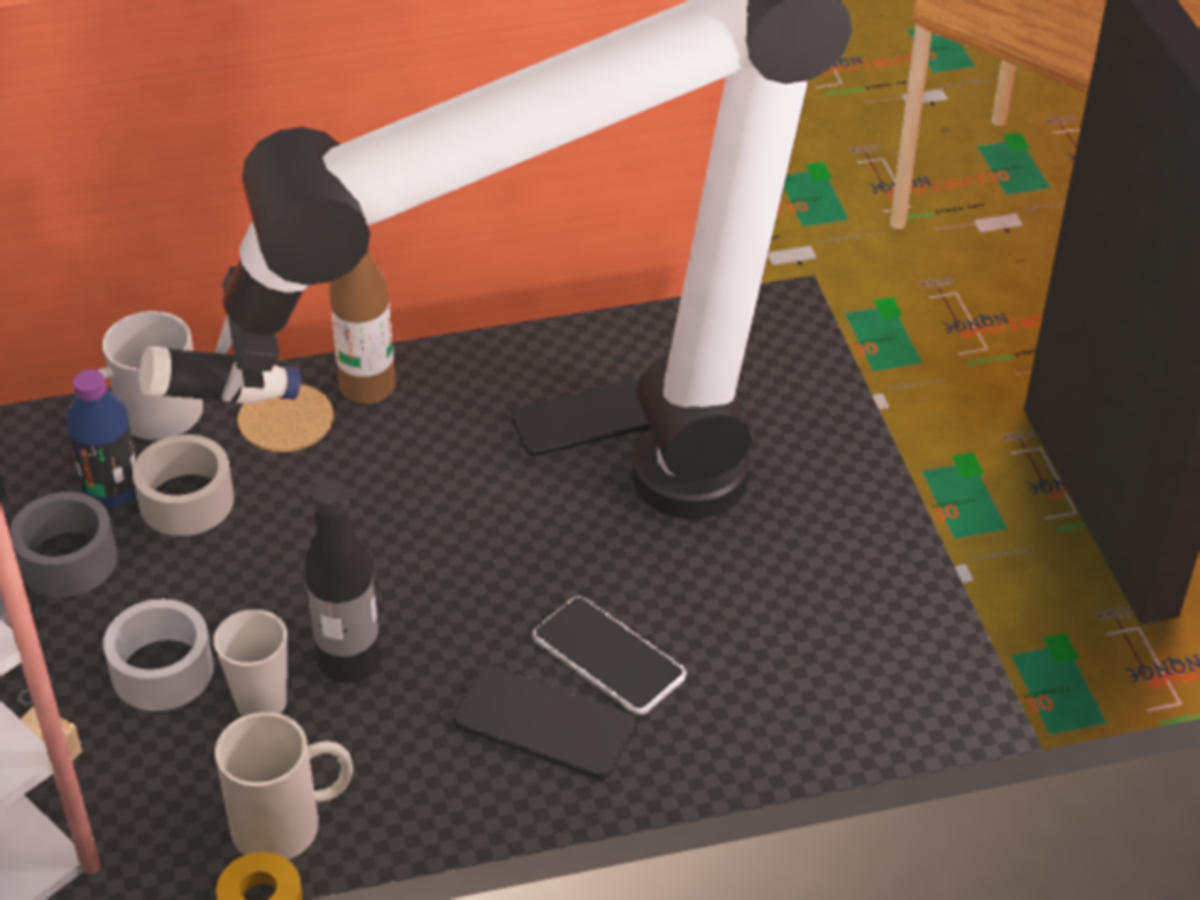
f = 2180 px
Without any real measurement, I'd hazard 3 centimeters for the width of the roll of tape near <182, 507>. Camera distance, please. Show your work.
Actual size ≈ 9.2 cm
Edges: (138, 494), (230, 475)
Apparent size = √((230 - 138)² + (494 - 475)²) = 94 px
Distance from the camera = focal length × actual size / apparent size = 2180 × 9.2 / 94 = 213.4 cm
